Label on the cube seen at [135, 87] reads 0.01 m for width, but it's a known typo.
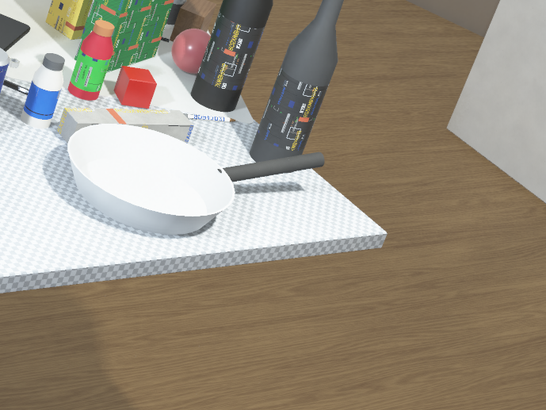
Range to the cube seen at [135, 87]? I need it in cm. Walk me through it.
True span ≈ 6.2 cm
Endpoints: (115, 84), (155, 90)
Apparent span = √((155 − 115)² + (90 − 84)²) = 40 px
Focal length ≈ 1670 px
Distance from the camera = focal length × true span ÷ apparent span = 1670 × 6.2 ÷ 40 = 258.9 cm
